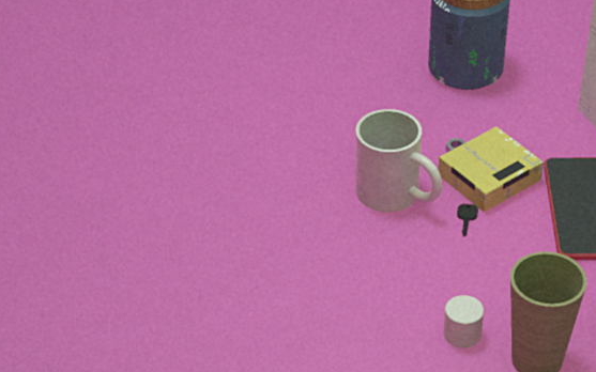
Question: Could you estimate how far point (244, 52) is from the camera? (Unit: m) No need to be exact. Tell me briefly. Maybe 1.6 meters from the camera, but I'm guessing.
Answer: In camera coordinates, point (244, 52) has a depth of 1.7 meters.

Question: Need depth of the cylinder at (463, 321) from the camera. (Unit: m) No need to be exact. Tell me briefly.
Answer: The camera sees the cylinder at (463, 321) at a depth of 1.3 meters.

